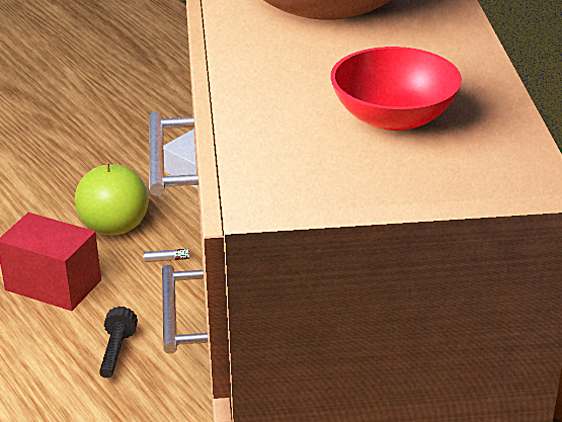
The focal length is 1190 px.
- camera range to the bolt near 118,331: 106 centimeters
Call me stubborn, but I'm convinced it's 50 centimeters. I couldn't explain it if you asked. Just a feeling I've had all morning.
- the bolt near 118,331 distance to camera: 106 centimeters
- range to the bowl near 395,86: 79 centimeters
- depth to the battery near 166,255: 117 centimeters
